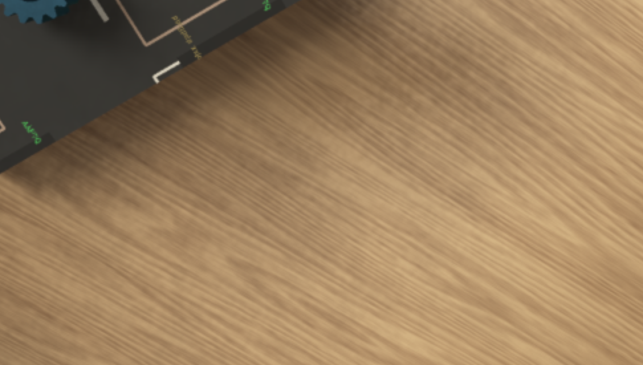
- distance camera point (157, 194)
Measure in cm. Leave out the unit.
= 33
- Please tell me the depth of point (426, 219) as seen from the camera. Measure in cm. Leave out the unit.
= 33.9
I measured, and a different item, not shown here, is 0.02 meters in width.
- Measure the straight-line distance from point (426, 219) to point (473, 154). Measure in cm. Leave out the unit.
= 3.7
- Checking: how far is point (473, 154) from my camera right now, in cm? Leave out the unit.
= 33
